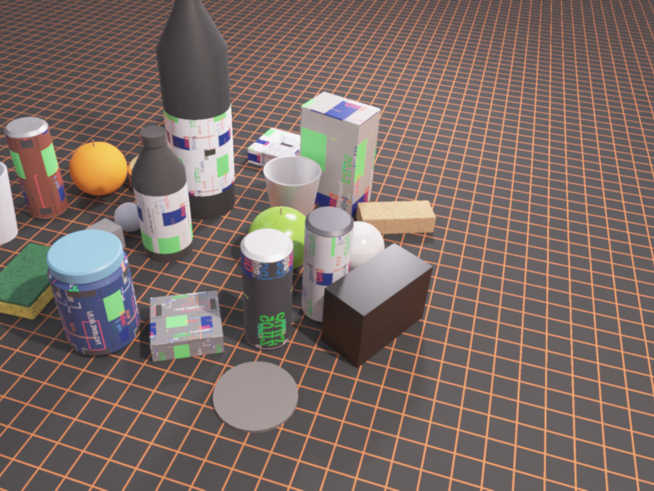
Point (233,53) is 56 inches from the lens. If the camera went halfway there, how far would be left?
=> 28 inches
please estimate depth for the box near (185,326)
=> Roughly 27.3 inches
